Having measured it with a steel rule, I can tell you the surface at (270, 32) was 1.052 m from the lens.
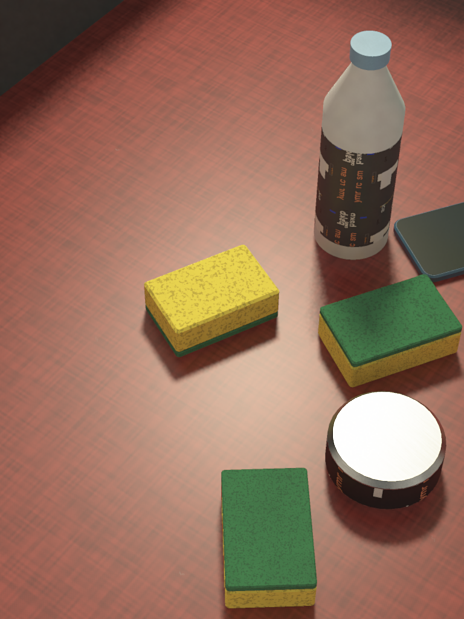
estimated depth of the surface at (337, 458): 0.756 m
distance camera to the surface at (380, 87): 0.798 m
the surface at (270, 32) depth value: 1.052 m
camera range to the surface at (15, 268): 0.886 m
